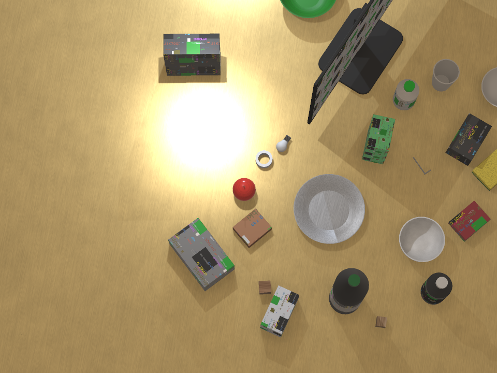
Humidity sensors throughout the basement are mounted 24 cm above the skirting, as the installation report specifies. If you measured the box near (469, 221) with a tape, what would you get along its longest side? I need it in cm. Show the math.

Depth ≈ 359.4 cm
Opposite edges: (456, 232), (482, 210)
Size in the image = √((482 - 456)² + (232 - 210)²) = 34 px
Focal length ≈ 1310 px
Physical size = depth · size in the image / focal length = 359.4 · 34 / 1310 = 9.3 cm
